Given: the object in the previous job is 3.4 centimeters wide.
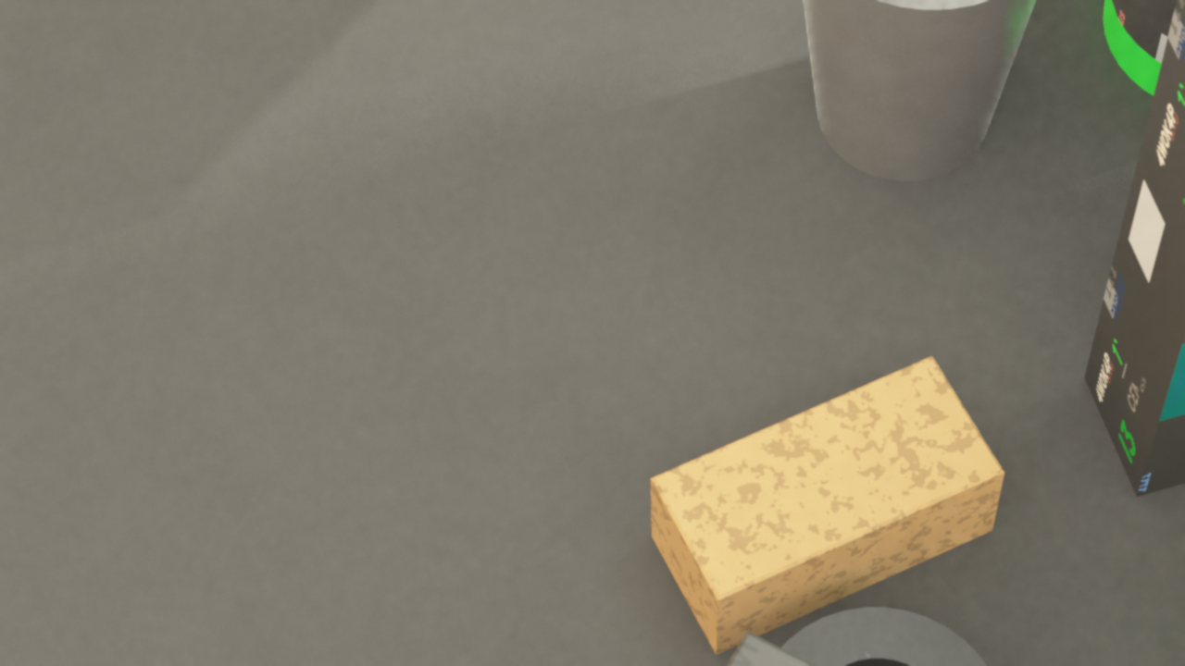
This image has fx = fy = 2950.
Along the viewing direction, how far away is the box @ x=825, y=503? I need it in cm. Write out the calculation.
Actual size ≈ 4.6 cm
Edge pixels: (789, 418), (865, 586)
Size in pixels = √((865 − 789)² + (586 − 418)²) = 184 px
Distance from the camera = focal length × actual size / size in pixels = 2950 × 4.6 / 184 = 73.7 cm
